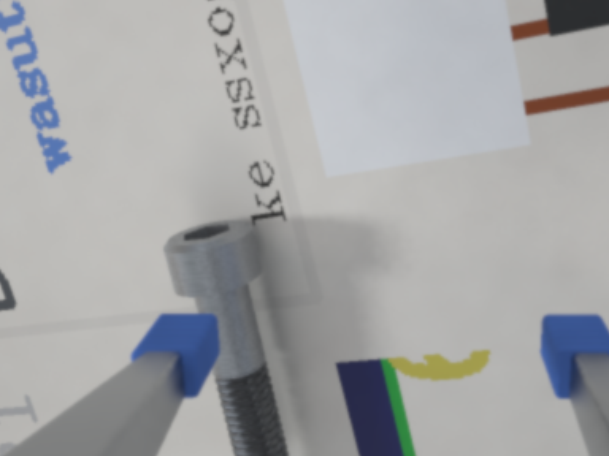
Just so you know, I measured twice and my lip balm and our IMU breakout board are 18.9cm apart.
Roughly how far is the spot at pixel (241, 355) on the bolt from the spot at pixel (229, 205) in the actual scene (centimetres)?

About 4.3cm

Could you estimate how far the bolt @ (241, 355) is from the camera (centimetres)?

About 22.2cm

